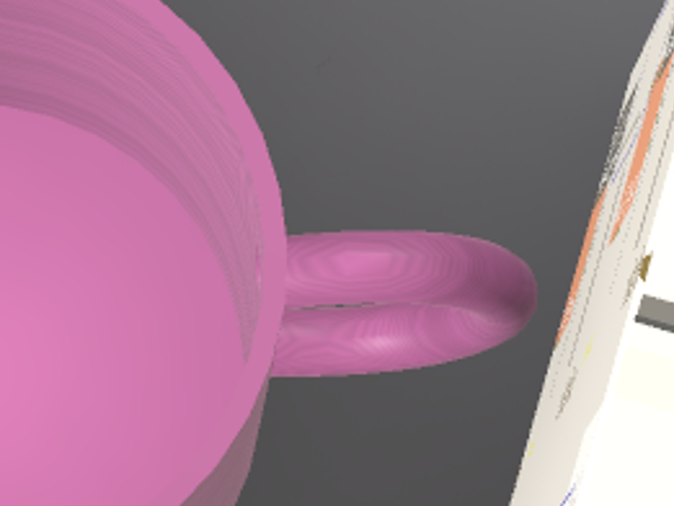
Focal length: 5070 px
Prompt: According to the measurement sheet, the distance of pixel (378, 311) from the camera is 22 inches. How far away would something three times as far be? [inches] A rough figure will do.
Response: 66 inches

